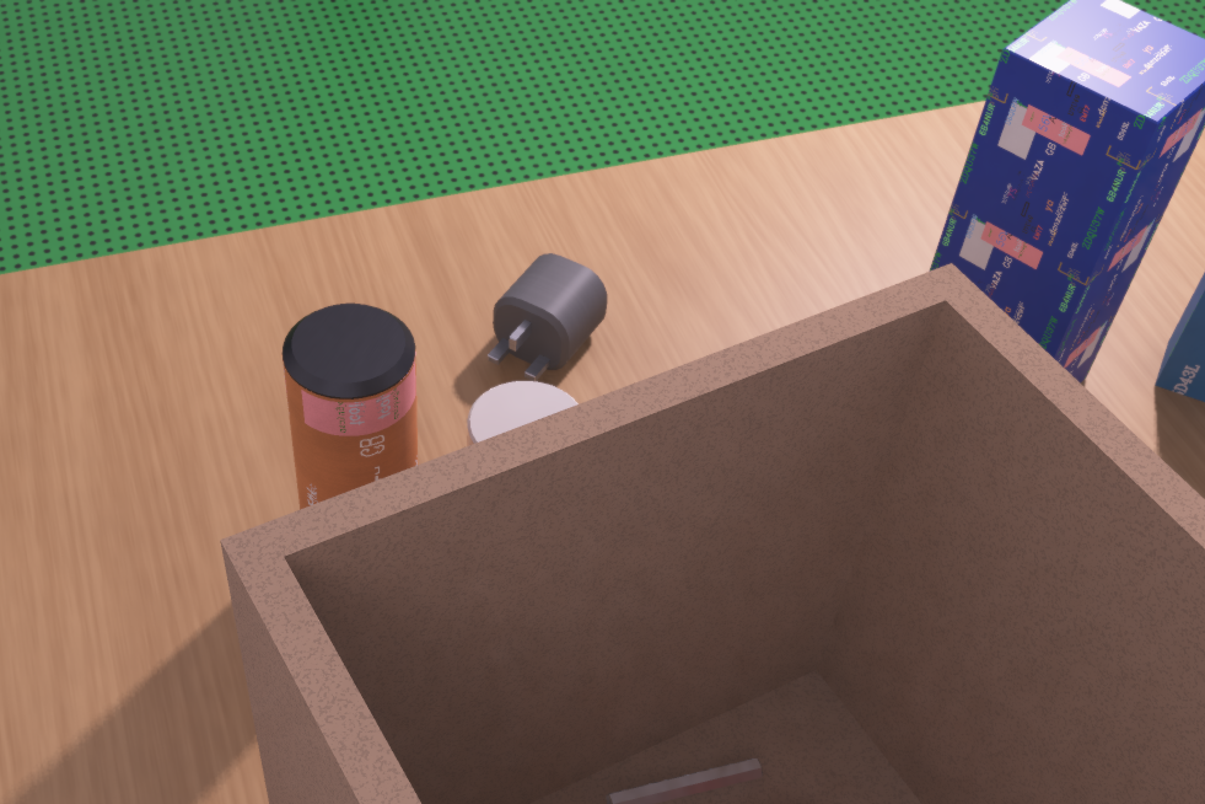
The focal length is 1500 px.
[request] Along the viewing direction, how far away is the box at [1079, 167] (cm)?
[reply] The camera is 63.2 cm from the box at [1079, 167].
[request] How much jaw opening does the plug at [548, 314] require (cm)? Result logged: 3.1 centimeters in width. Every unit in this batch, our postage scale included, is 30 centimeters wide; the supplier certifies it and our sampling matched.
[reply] The answer is 3.1 cm.
